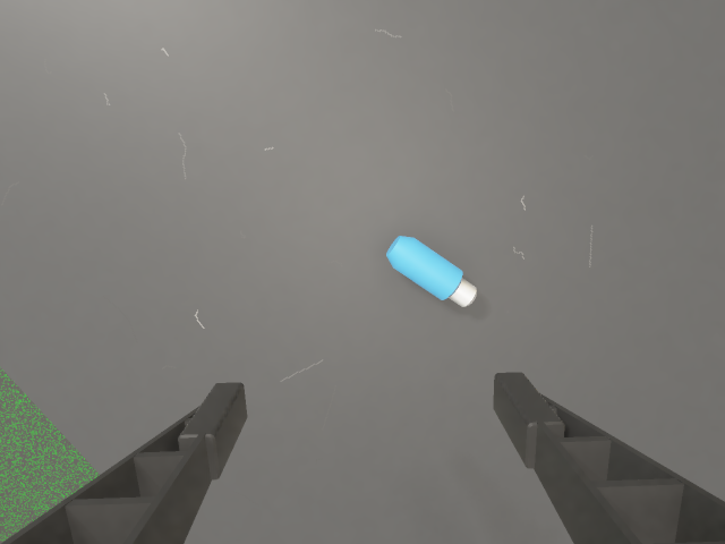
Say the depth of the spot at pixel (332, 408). 25.6 centimeters.
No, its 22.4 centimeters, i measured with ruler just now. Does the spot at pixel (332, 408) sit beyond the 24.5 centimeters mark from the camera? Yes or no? No
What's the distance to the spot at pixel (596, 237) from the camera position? It's 20.7 centimeters away.
